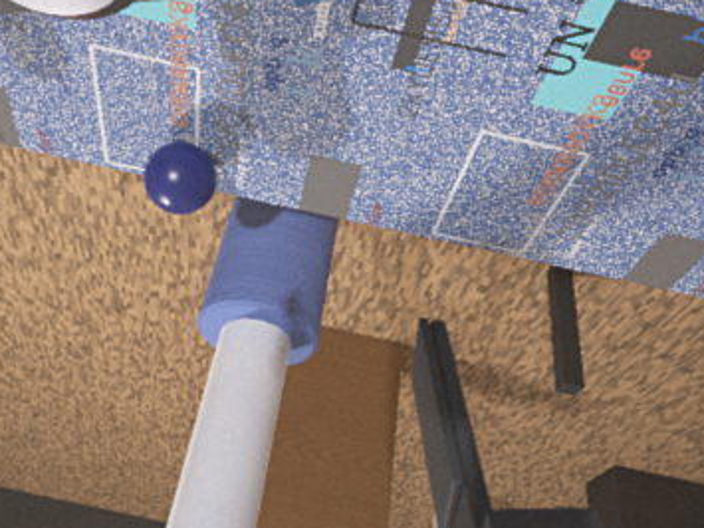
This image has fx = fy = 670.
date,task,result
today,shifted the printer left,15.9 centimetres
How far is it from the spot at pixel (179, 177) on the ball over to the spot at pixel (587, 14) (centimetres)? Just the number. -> 20.4
